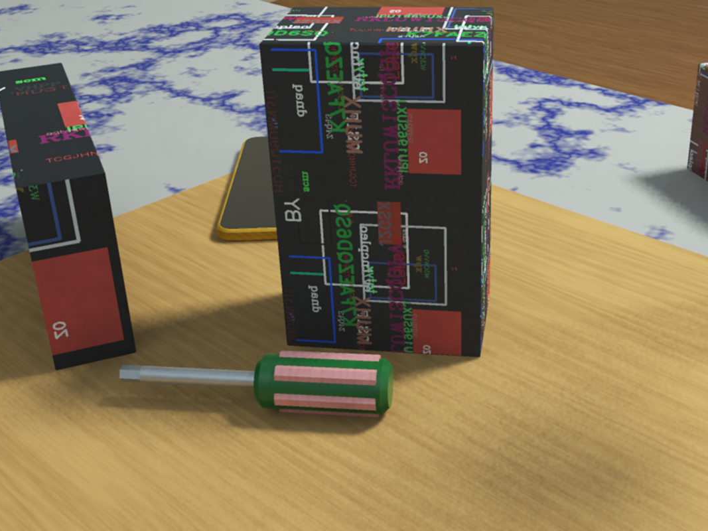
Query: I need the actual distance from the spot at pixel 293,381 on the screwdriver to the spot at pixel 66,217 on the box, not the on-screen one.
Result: 13 centimetres
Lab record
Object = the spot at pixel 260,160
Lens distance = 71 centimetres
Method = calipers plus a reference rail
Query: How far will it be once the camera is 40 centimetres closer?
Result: 31 centimetres
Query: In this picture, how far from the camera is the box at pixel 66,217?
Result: 47 centimetres
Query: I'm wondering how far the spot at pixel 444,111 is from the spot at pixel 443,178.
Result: 3 centimetres
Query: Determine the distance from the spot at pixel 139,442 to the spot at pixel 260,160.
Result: 30 centimetres
